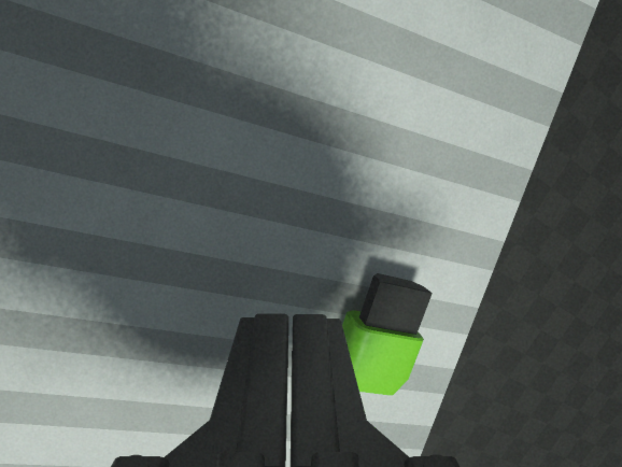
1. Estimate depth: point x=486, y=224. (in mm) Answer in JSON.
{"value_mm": 127}
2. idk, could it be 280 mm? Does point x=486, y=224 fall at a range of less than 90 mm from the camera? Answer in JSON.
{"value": false}
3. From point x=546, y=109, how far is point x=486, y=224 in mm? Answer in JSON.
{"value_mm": 37}
